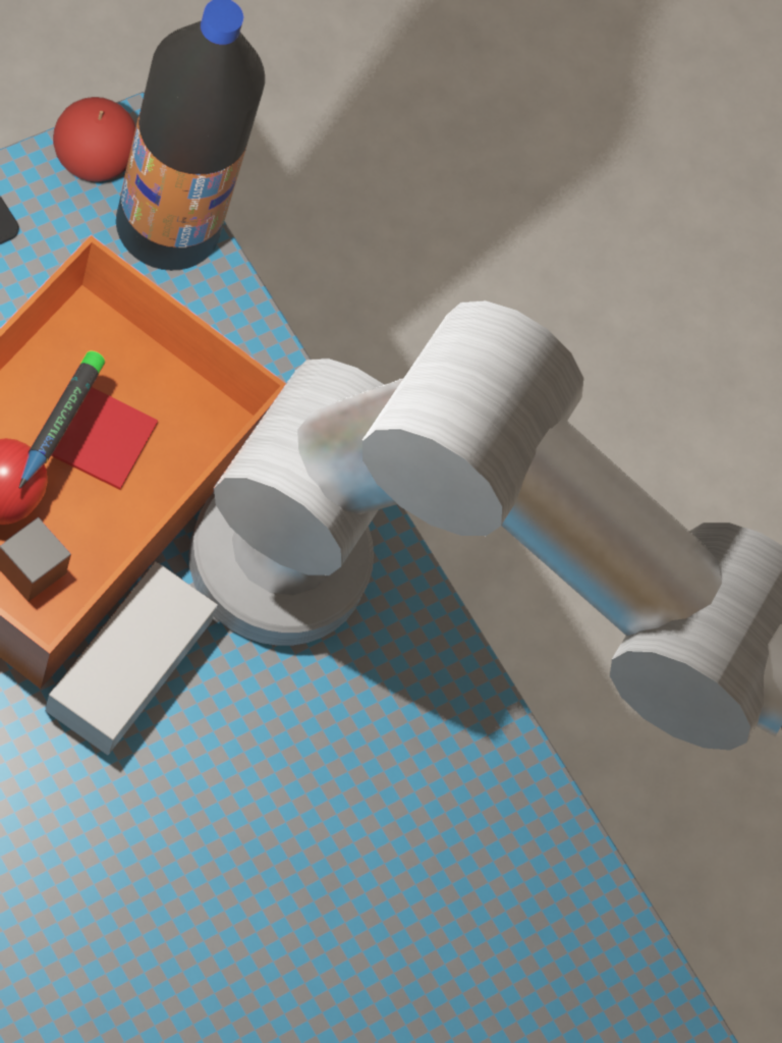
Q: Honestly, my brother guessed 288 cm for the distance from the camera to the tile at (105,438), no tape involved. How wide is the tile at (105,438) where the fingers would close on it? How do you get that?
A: Distance from the camera ≈ 234.0 cm
Endpoints: (72, 419), (138, 456)
Apparent size = √((138 − 72)² + (456 − 419)²) = 76 px
Focal length ≈ 2930 px
Physical size = distance from the camera × apparent size / focal length = 234.0 × 76 / 2930 = 6.1 cm
